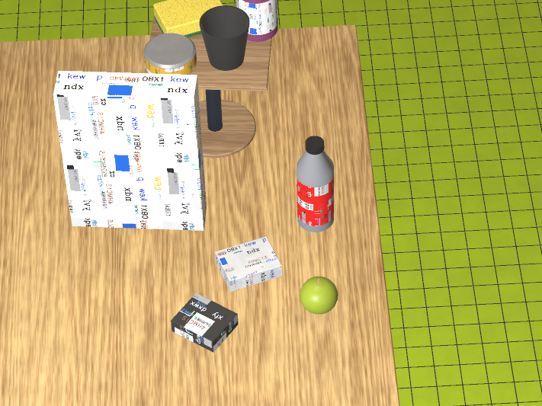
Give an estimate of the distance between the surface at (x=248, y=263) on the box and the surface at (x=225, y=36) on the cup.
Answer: 0.38 metres
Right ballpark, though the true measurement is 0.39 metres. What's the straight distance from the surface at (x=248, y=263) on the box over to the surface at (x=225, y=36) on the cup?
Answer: 0.39 metres
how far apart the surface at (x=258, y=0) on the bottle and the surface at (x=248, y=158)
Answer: 0.3 metres
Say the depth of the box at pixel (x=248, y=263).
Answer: 3.24 metres
